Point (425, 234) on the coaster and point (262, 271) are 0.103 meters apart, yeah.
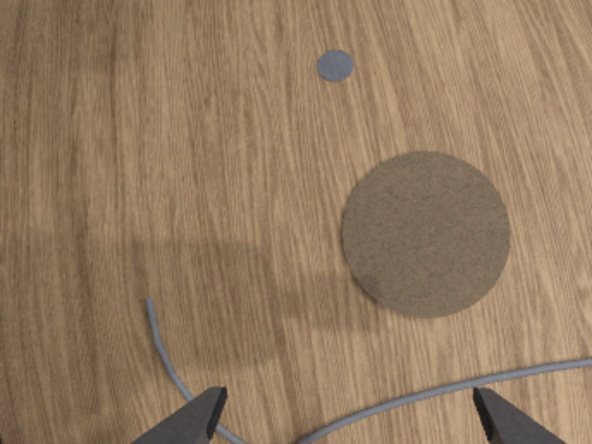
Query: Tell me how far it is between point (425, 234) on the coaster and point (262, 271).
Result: 0.103 meters
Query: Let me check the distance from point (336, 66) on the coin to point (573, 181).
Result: 0.173 meters
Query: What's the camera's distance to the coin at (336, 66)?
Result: 0.32 meters
